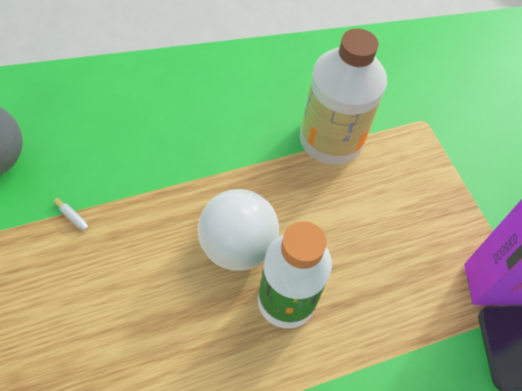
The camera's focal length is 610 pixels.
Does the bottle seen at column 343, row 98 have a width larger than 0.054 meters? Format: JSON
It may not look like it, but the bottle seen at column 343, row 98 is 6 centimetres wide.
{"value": true}

